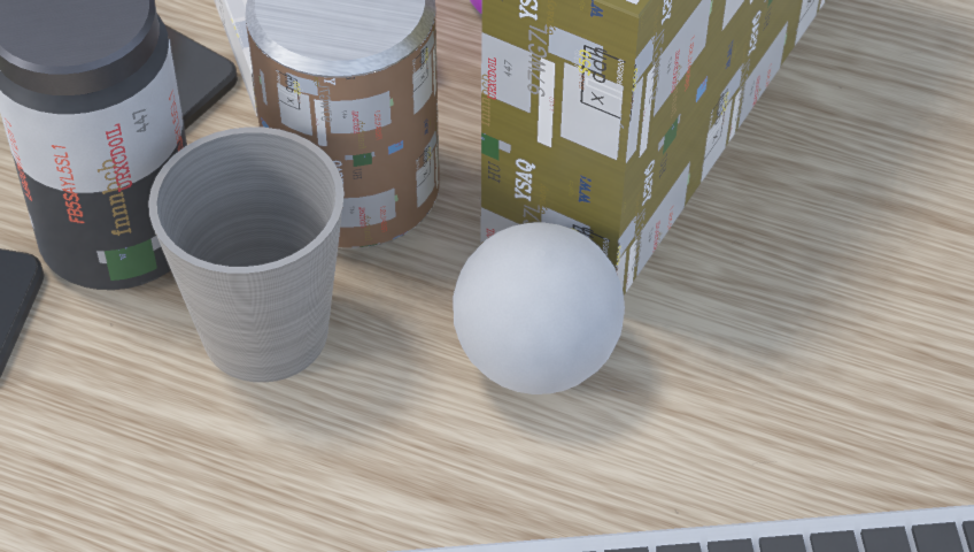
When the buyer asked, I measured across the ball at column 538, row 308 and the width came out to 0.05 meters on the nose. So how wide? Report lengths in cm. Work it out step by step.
Real size ≈ 5.0 cm (your figure)
There's nothing to calculate: the width is 5.0 cm.
